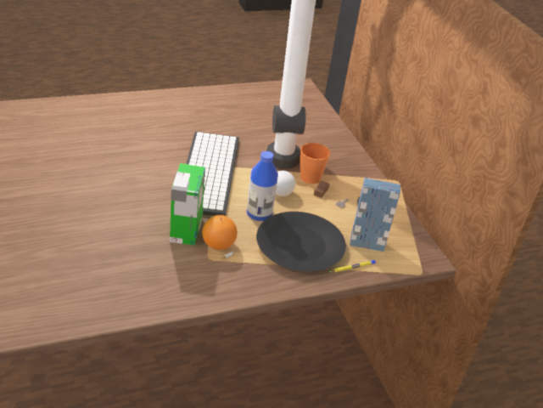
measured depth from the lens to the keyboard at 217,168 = 1.95 meters
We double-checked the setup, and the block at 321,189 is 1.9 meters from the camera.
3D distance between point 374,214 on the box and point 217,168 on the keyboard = 0.46 meters
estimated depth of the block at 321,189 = 1.9 meters
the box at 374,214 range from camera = 1.69 meters
